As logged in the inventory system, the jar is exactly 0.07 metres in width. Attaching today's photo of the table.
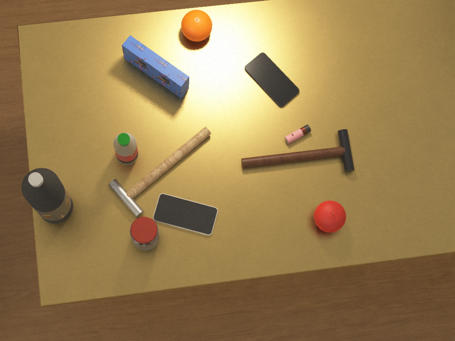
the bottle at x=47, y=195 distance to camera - 1.97 metres
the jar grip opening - 0.07 metres
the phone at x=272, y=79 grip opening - 0.08 metres
